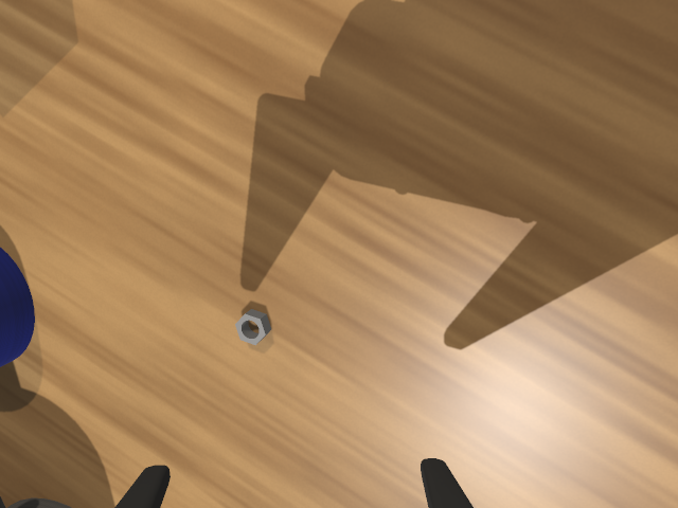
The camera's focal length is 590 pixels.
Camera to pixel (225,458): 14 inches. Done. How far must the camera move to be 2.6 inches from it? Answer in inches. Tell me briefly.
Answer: Going by the figure you gave, it's 11.4 inches.
